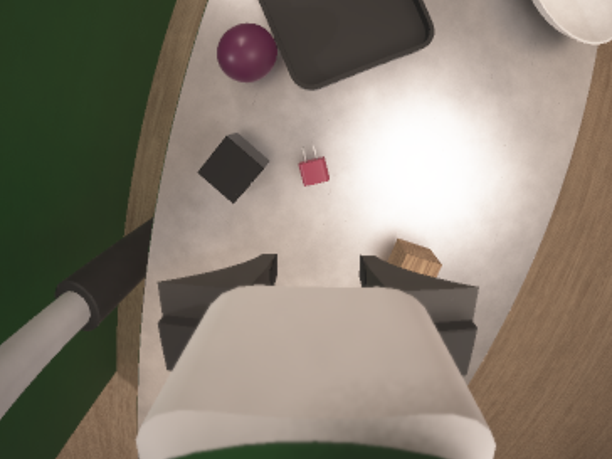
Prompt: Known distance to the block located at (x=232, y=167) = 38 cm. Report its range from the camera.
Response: 38 cm

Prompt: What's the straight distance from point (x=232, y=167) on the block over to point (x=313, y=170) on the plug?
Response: 9.1 cm

